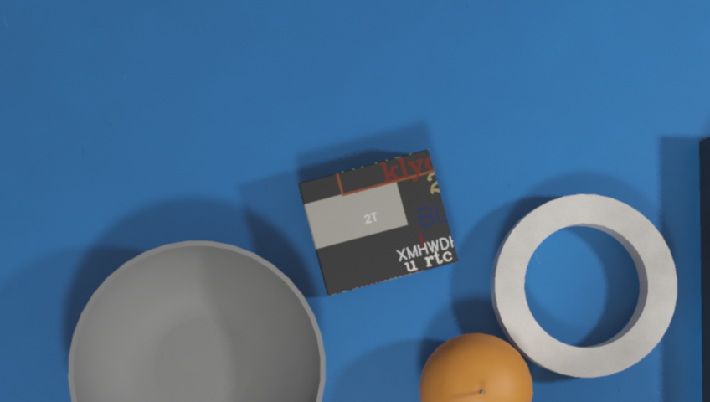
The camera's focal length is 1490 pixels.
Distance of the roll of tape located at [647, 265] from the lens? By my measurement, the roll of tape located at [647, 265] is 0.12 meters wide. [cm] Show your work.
Actual span ≈ 12.0 cm (from the question)
Endpoints: (491, 286), (676, 286)
Span in the image = 676 - 491 = 185 px
Distance from the camera = focal length × actual span / span in the image = 1490 × 12.0 / 185 = 96.6 cm
